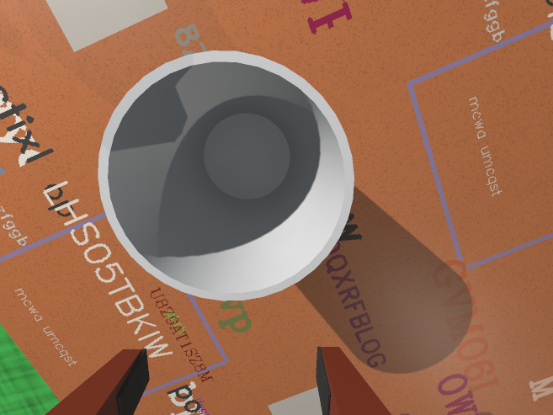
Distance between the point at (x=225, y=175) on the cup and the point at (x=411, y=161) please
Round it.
11 centimetres
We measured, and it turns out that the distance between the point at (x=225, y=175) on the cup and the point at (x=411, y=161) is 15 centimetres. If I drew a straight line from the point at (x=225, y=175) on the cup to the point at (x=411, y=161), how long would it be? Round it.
15 centimetres
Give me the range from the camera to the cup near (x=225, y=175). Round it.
25 centimetres
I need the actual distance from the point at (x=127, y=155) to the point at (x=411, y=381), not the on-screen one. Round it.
33 centimetres
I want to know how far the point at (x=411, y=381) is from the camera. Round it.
31 centimetres
